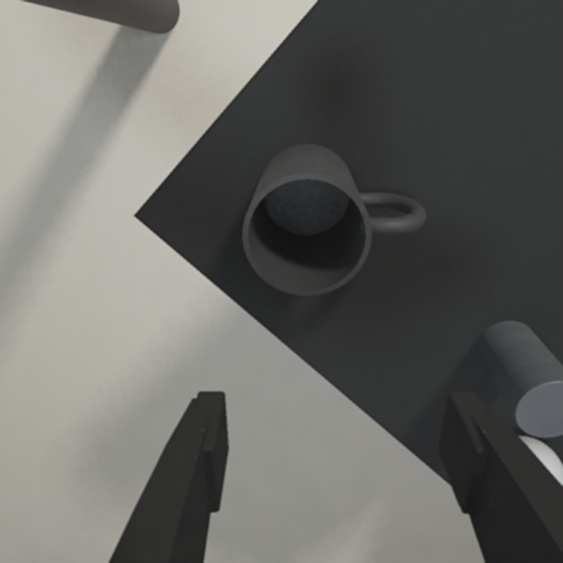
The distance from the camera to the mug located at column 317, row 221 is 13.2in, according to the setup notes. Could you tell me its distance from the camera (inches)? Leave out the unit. 13.2
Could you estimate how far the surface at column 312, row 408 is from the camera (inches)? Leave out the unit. 52.7
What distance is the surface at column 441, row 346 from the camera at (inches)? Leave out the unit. 14.9
